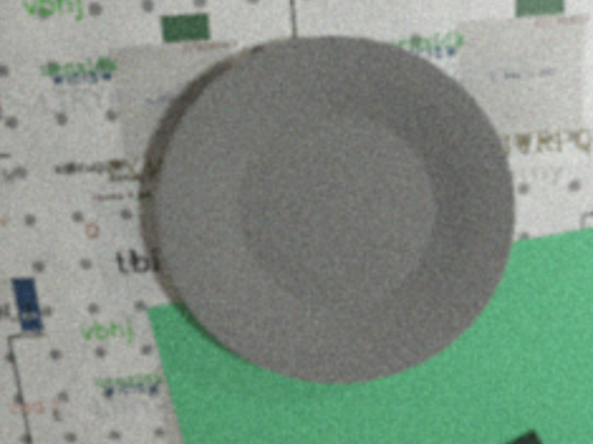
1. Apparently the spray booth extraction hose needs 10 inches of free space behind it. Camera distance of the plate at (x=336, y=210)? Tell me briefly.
The depth of the plate at (x=336, y=210) is 17.4 inches.
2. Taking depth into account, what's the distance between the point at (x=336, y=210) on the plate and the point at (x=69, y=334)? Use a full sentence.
Measured in 3D, the distance from the point at (x=336, y=210) on the plate to the point at (x=69, y=334) is 7.8 inches.
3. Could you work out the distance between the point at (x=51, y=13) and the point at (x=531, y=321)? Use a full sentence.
Between the point at (x=51, y=13) and the point at (x=531, y=321), the distance is 13.8 inches.
